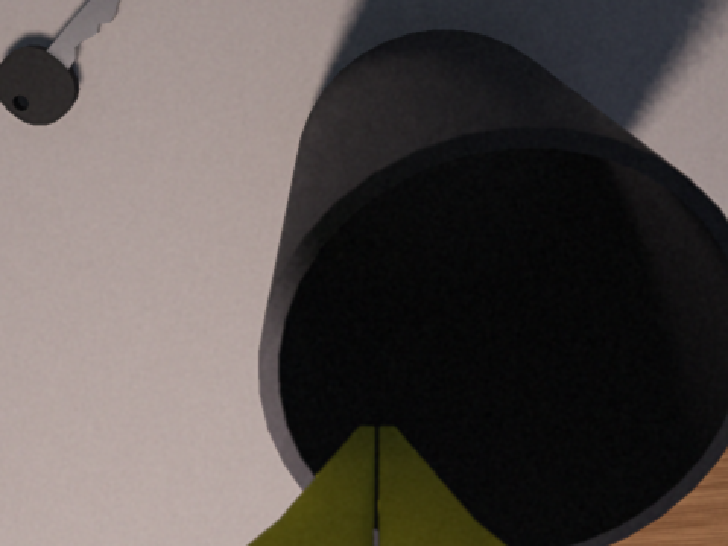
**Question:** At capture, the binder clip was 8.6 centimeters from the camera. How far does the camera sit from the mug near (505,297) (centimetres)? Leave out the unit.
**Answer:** 22

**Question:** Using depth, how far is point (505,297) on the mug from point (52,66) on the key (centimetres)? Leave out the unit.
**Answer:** 13.2

